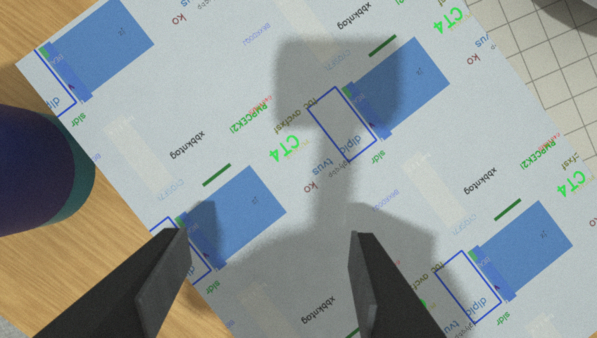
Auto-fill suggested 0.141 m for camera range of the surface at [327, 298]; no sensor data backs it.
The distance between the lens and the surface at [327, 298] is 0.123 m.
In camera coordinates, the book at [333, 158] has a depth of 0.123 m.
